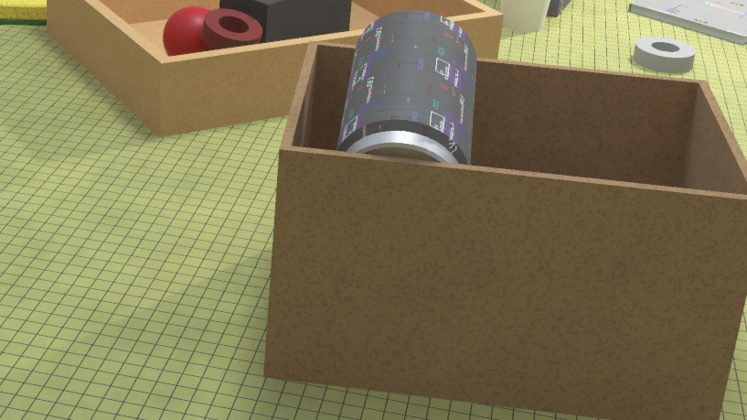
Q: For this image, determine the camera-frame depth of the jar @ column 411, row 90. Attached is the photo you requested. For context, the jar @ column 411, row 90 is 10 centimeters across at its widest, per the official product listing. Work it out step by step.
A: True size: about 10.0 cm (your figure)
Edge pixels: (350, 77), (474, 91)
Size in the image = sqrt((474 - 350)^2 + (91 - 77)^2) = 125 px
Focal length: about 1310 px
Distance = focal length * true size / size in the image = 1310 * 10.0 / 125 = 104.8 cm
